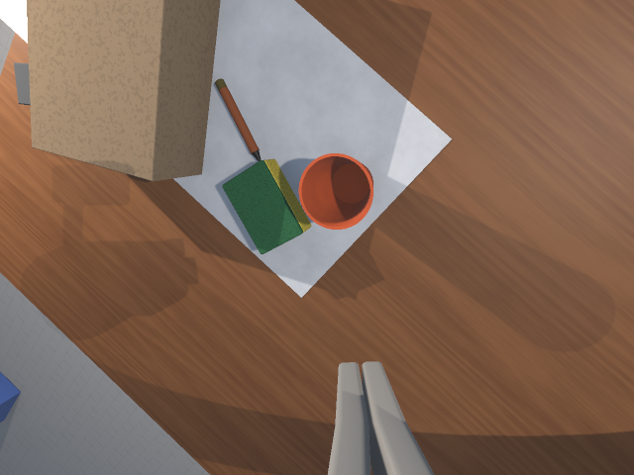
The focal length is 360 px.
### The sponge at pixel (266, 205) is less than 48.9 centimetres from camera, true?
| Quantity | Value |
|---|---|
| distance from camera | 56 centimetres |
no

